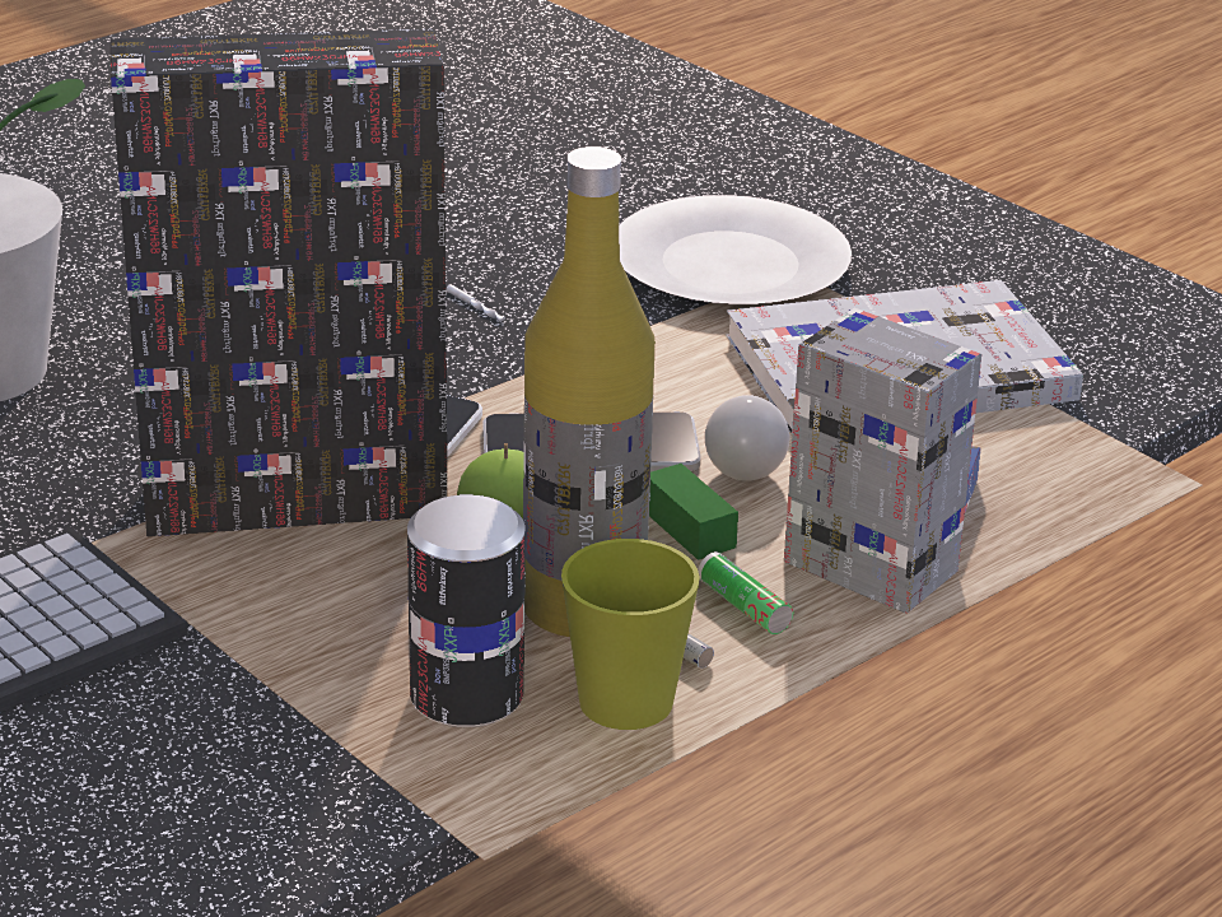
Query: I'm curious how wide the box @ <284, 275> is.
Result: 0.19 m
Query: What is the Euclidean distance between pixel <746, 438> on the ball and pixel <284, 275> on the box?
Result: 0.32 m
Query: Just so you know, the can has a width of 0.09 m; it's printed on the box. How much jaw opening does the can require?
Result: 0.09 m
